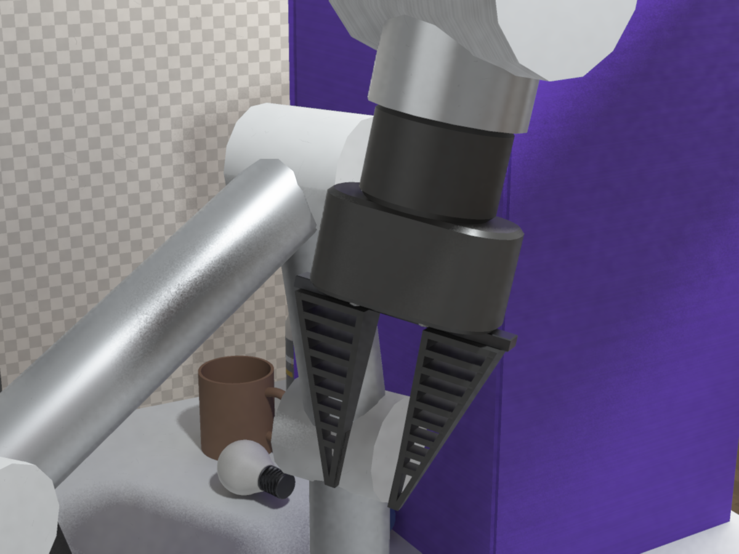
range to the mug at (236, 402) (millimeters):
1260
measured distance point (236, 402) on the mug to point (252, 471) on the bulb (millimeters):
97
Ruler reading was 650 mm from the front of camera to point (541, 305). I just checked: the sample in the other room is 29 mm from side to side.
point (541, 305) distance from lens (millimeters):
650
